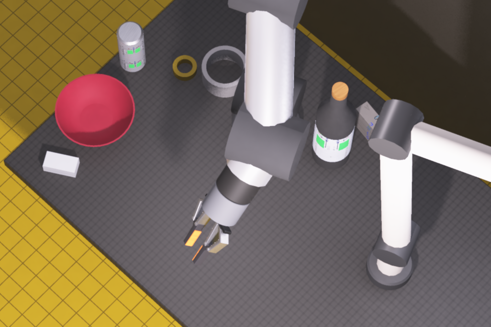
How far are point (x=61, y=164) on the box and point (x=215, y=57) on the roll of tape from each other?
approx. 0.39 m
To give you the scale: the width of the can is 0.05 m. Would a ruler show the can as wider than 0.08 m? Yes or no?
no
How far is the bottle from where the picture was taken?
approx. 3.31 m
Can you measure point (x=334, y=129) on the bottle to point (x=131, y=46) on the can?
approx. 0.44 m
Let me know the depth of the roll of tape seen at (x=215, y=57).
approx. 3.55 m
